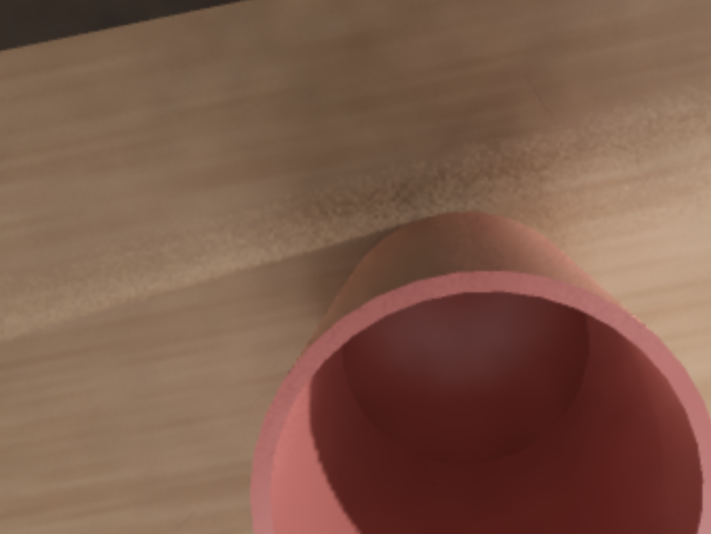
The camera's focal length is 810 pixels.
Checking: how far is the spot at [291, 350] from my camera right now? About 22 cm.
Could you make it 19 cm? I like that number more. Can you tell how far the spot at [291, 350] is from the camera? Looks like 22 cm.
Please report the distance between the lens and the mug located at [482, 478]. Its depth is about 21 cm.
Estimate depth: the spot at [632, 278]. The depth is 21 cm.
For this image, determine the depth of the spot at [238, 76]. Depth: 21 cm.
